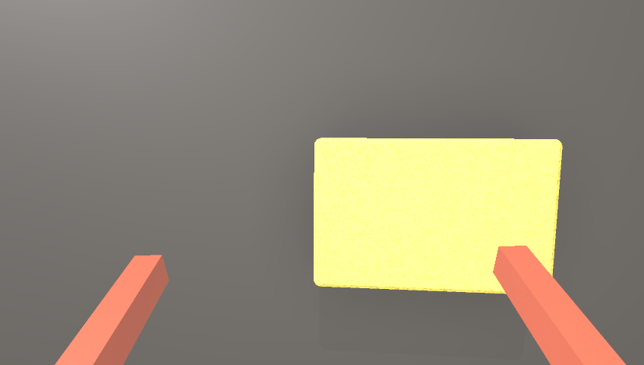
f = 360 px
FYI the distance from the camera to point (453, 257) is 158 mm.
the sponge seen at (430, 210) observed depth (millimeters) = 157
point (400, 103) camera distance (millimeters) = 183
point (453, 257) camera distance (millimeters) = 158
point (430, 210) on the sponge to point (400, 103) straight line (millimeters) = 58
